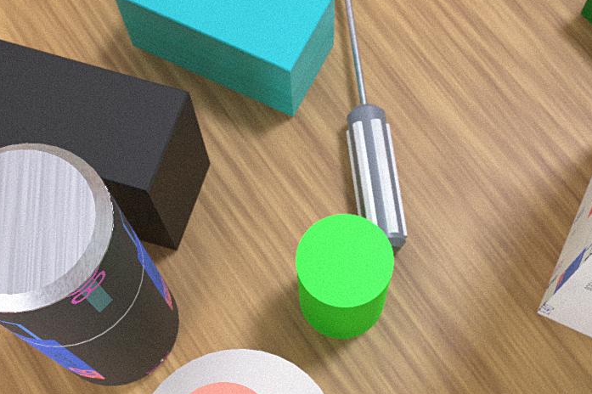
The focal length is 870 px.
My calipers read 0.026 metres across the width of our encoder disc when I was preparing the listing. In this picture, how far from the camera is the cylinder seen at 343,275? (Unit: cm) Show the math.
Real span ≈ 3.6 cm
Edge pixels: (297, 276), (391, 276)
Apparent span = 391 - 297 = 94 px
Distance from the camera = focal length × real span / apparent span = 870 × 3.6 / 94 = 33.3 cm
